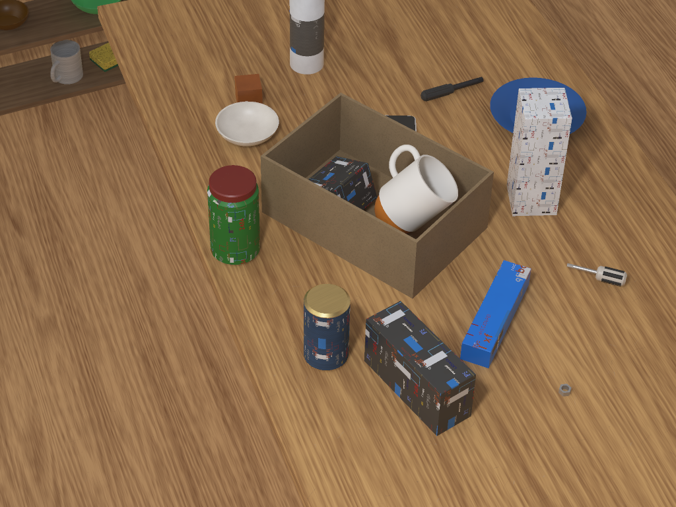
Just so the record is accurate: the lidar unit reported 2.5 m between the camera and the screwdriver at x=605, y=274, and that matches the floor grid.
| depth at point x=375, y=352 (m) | 2.3 |
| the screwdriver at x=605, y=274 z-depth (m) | 2.5 |
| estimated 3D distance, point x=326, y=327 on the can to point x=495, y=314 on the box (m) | 0.3 |
